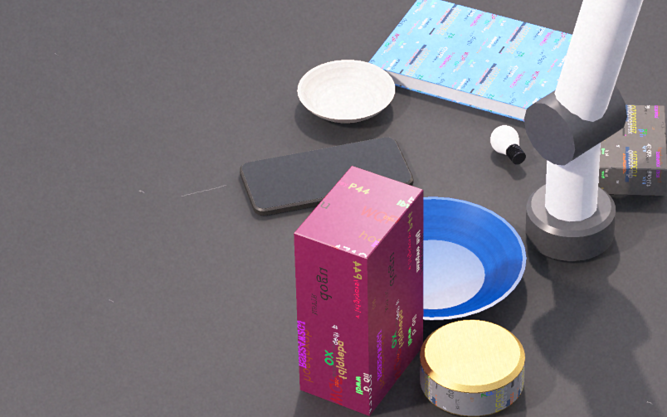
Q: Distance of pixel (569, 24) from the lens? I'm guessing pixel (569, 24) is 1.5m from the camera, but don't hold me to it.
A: 2.53m
